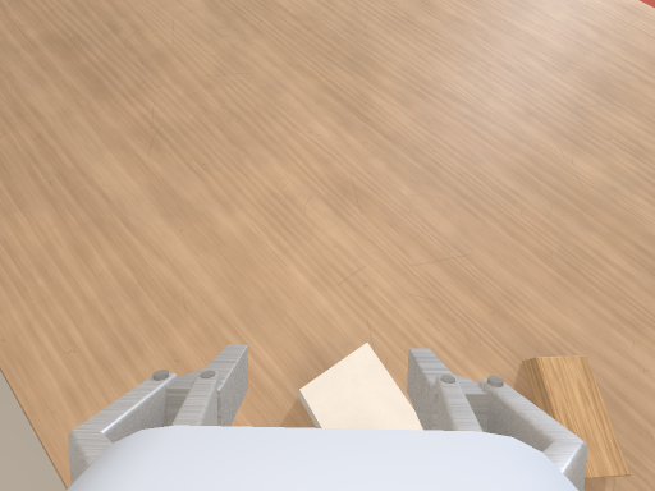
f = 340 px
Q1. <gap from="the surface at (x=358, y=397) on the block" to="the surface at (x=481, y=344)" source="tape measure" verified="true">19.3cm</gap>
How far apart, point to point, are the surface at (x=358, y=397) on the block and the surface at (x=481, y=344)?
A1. 19.3cm

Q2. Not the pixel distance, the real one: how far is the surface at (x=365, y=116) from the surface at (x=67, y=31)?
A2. 51.1cm

